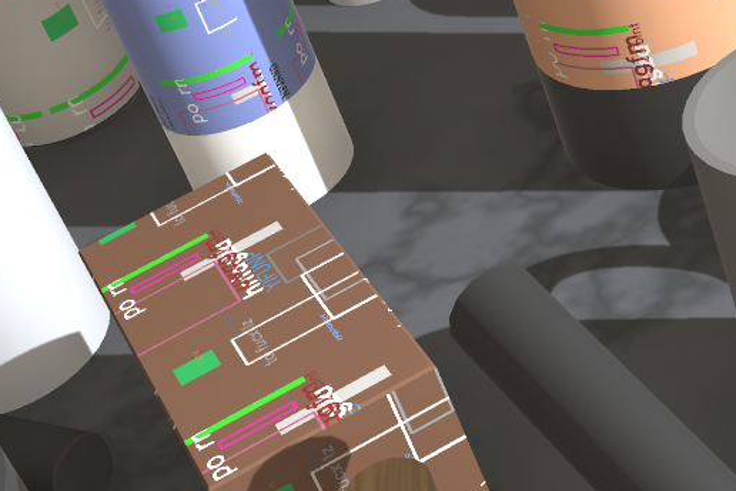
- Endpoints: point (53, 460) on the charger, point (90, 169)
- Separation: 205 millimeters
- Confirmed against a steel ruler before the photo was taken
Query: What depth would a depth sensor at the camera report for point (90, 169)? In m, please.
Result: 0.785 meters
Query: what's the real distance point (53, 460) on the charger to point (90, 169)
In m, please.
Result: 0.205 meters
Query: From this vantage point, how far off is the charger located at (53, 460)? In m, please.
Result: 0.604 meters
